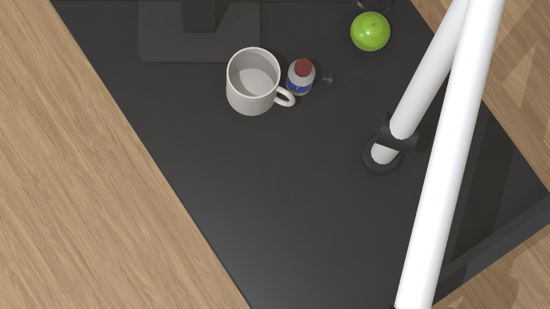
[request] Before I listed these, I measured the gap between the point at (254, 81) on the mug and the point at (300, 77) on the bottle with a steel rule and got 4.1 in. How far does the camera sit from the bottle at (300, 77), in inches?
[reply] 59.1 in
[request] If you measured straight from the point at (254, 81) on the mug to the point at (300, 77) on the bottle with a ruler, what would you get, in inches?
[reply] 4.1 in
